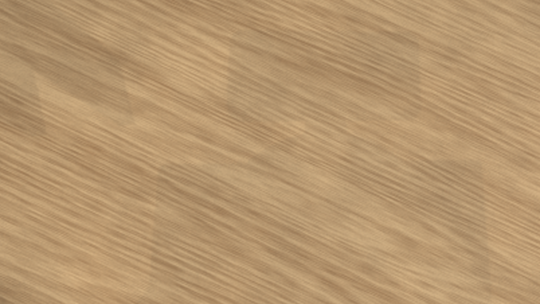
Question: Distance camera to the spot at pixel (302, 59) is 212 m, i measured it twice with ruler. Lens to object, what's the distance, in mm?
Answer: 212 m can't be right. It looks like about 212 mm.

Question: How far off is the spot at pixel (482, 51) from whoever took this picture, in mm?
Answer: 215 mm.

